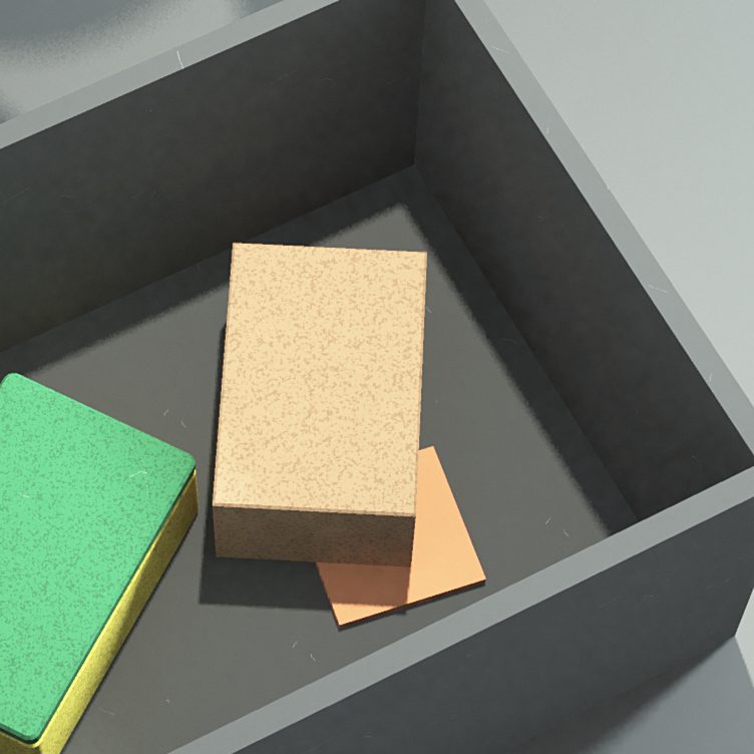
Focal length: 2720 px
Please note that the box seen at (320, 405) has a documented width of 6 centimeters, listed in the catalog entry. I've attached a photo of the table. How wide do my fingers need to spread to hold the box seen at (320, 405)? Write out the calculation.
Actual span = 6.0 cm (your figure)
There's nothing to calculate: the width is 6.0 cm.
